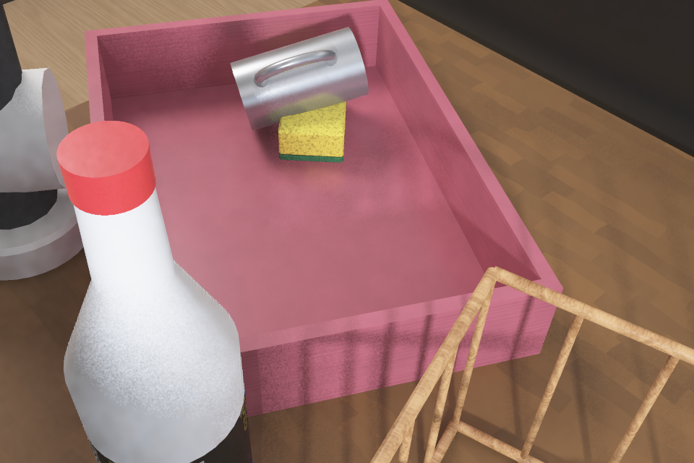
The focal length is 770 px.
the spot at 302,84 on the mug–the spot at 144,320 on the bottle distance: 42.8 centimetres.
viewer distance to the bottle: 29.6 centimetres.
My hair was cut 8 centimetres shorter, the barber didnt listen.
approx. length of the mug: 11.3 centimetres.
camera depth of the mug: 68.9 centimetres.
